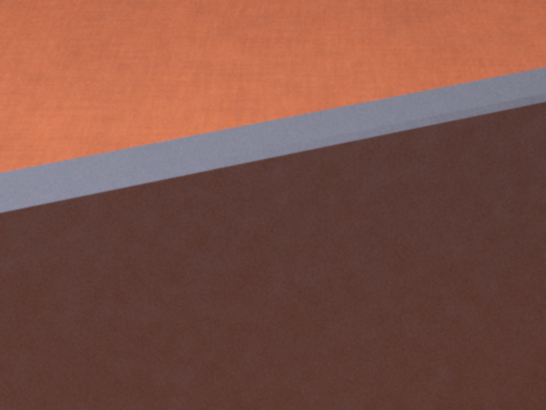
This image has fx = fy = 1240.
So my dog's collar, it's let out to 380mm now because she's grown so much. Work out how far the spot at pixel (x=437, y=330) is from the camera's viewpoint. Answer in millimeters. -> 256mm.
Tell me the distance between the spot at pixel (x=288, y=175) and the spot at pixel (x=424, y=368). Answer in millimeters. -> 81mm.
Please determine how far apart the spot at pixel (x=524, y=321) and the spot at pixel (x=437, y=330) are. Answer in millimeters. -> 23mm.
